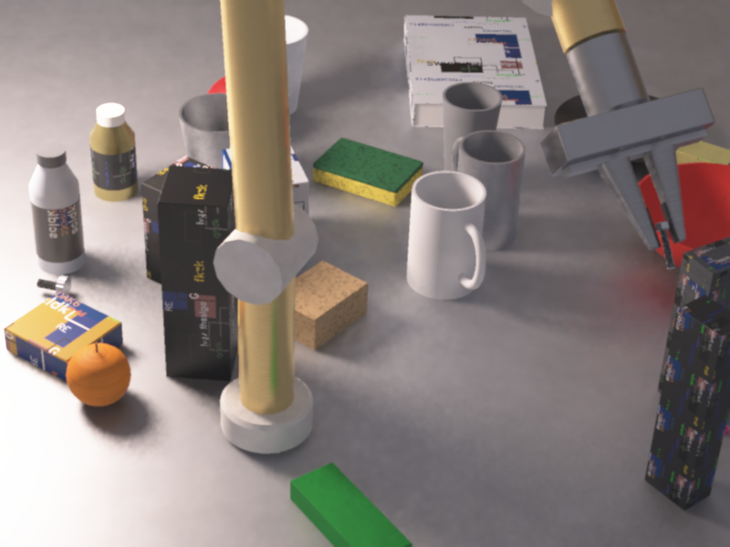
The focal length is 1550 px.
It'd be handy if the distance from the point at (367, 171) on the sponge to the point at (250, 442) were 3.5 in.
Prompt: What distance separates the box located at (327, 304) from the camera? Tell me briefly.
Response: 60.8 in.

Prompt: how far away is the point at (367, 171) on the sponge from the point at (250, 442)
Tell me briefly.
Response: It comes to 18.4 in.

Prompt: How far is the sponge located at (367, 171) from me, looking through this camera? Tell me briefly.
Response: 69.9 in or so.

